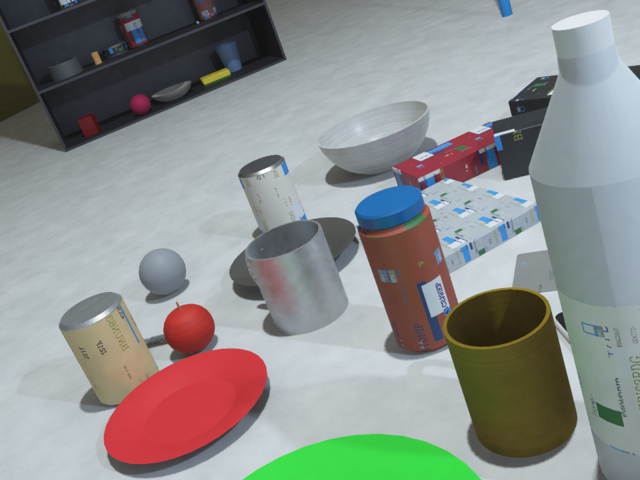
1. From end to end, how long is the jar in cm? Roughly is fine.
16 cm
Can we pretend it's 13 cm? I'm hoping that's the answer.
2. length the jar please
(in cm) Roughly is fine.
16 cm
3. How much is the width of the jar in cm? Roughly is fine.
7 cm
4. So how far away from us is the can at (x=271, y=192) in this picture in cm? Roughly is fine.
108 cm
